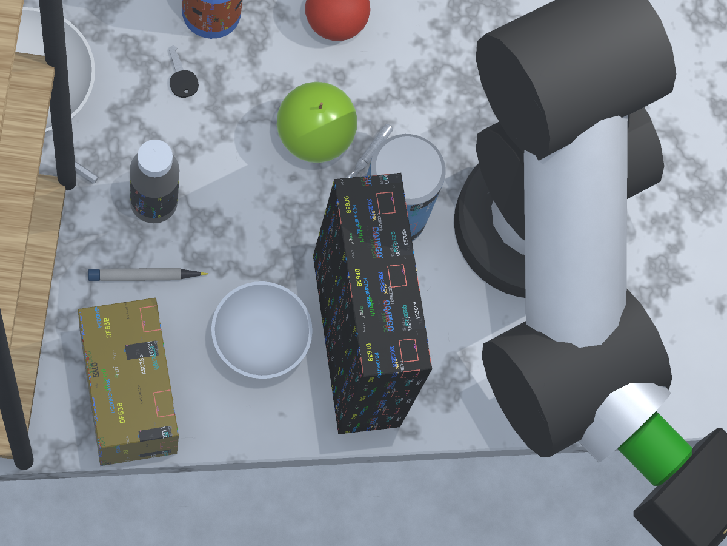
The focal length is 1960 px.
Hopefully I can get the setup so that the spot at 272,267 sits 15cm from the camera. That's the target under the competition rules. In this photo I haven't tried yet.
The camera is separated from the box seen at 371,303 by 158cm.
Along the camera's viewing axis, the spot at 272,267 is 179cm out.
